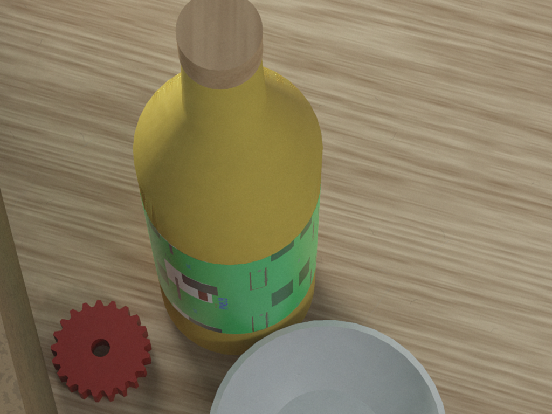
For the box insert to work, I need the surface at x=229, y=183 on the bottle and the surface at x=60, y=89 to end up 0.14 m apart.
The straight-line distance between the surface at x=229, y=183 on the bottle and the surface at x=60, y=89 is 0.266 m.
